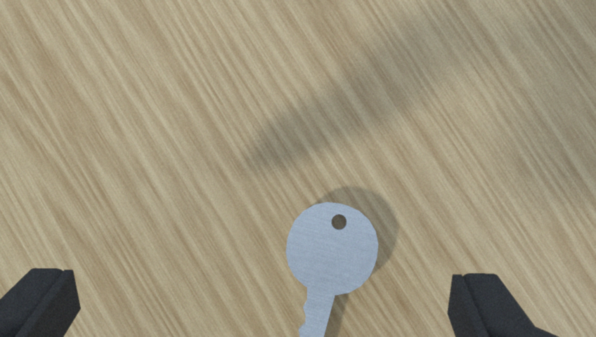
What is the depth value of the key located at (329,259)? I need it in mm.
139 millimeters.
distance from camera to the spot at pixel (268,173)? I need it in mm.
145 millimeters.
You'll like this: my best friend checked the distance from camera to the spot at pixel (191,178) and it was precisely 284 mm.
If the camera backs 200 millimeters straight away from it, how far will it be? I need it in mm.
484 millimeters.
